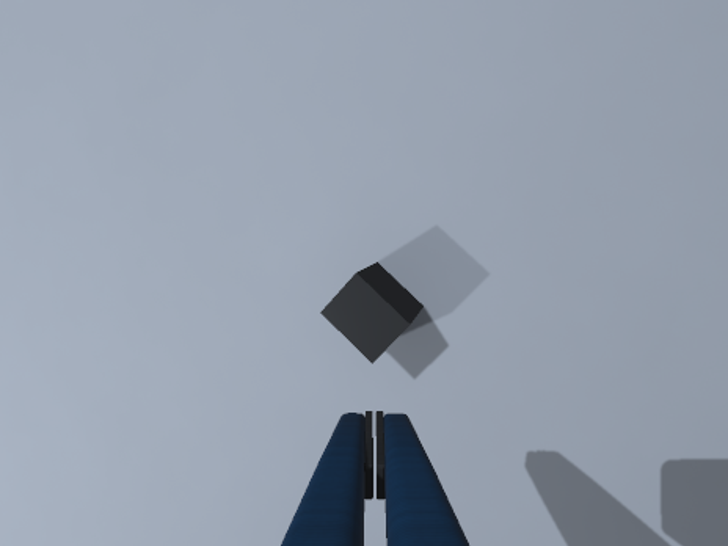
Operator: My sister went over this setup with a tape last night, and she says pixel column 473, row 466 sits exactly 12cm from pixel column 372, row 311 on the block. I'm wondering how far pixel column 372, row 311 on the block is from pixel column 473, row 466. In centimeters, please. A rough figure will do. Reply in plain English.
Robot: Straight-line distance, pixel column 372, row 311 on the block to pixel column 473, row 466: 12cm.
